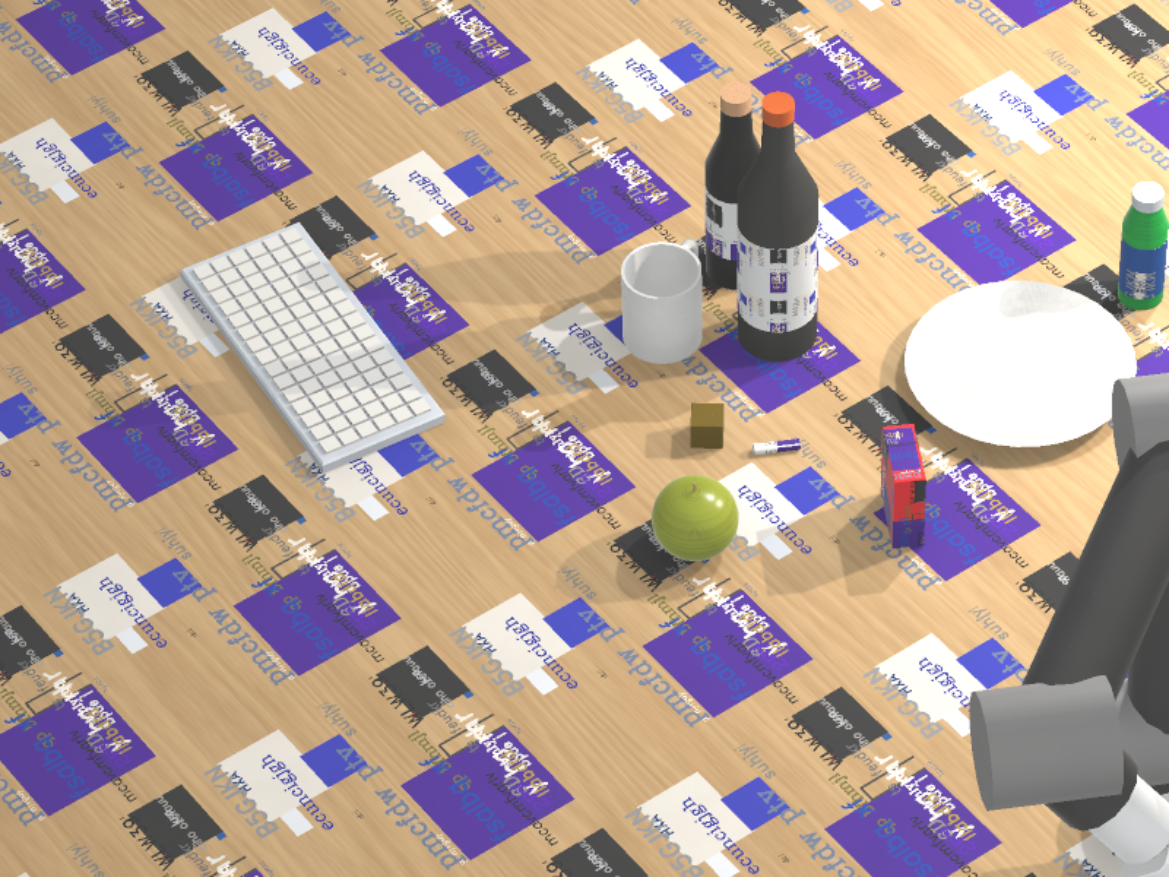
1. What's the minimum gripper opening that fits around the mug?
0.07 m.
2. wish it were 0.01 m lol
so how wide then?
0.07 m.
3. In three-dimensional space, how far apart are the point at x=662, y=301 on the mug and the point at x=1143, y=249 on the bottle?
0.46 m.
